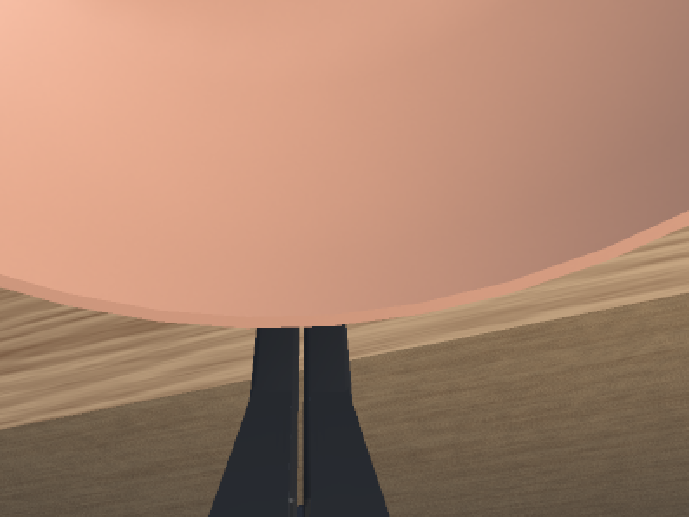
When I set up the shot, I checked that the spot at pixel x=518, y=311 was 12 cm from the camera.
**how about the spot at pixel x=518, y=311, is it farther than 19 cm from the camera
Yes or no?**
No

